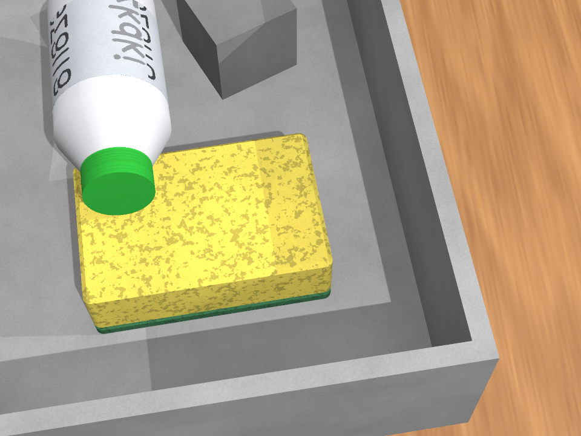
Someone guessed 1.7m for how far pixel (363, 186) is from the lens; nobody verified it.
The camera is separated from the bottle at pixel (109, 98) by 0.41m.
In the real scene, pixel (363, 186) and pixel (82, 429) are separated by 0.187m, point to point.
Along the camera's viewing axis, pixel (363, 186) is 0.475m out.
